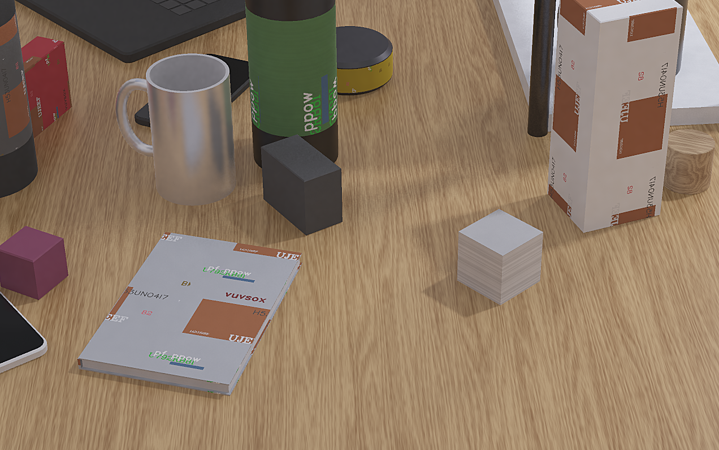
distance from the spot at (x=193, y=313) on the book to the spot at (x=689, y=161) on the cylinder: 0.444 metres
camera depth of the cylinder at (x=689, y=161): 1.355 metres
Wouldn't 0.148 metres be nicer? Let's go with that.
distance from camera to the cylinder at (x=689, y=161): 1.355 metres
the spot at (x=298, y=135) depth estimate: 1.381 metres
